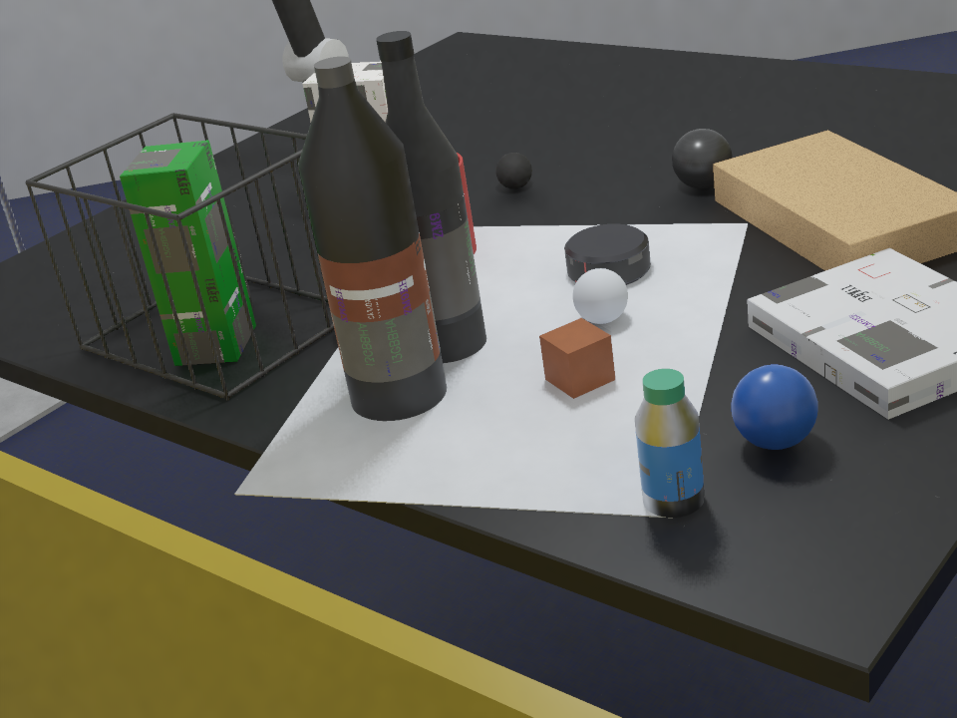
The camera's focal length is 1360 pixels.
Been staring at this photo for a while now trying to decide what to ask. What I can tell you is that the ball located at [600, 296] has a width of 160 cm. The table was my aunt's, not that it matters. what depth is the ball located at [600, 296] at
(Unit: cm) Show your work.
160 cm can't be right, so I'll go by the picture.
Real span: about 5.1 cm
Edge pixels: (580, 315), (619, 277)
Span in pixels = sqrt((619 - 580)^2 + (315 - 277)^2) = 54 px
Distance from the camera = focal length * real span / span in pixels = 1360 * 5.1 / 54 = 128.4 cm
